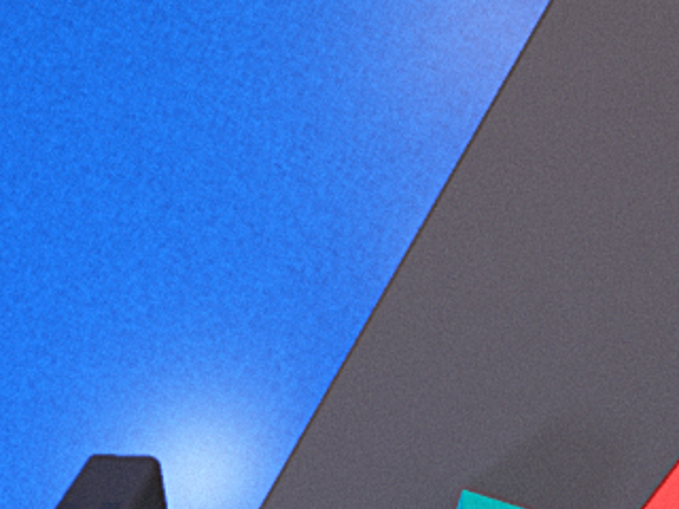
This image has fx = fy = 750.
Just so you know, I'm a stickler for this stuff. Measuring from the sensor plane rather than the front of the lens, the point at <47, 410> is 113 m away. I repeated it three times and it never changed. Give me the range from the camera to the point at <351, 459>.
36.7 centimetres
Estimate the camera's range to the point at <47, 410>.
Roughly 113 centimetres. The 113 m figure must have the wrong number or unit.
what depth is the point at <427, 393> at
36.1 centimetres
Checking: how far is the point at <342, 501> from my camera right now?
36.8 centimetres
